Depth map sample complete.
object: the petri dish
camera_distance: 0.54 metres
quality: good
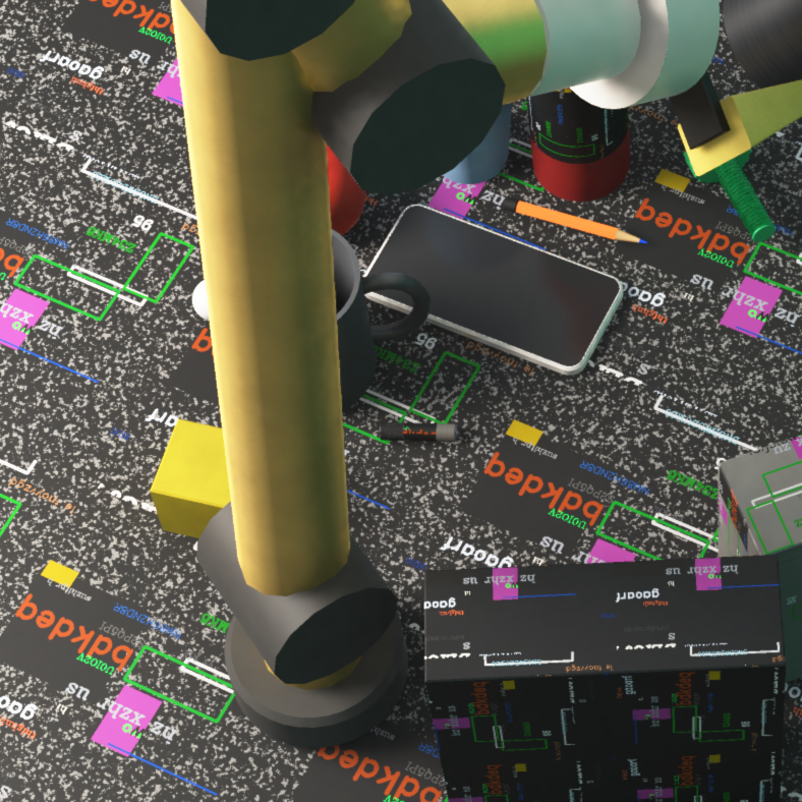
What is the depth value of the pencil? 1.83 metres
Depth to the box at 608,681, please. 1.47 metres
